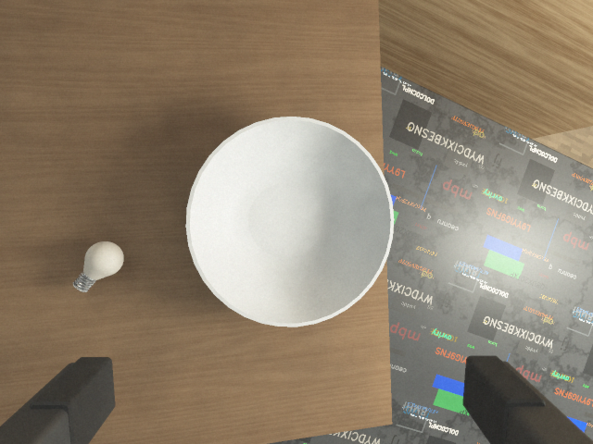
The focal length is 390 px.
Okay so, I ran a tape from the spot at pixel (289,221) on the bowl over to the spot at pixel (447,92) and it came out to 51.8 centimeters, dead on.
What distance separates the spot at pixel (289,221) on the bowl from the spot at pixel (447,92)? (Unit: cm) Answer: 51.8 centimetres
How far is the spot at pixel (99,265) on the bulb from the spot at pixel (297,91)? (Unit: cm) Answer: about 17.4 centimetres
